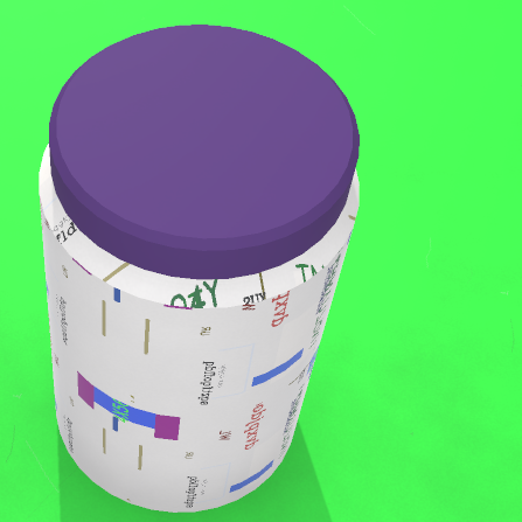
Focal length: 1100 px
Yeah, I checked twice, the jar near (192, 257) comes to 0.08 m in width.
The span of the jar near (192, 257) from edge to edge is 0.08 m.
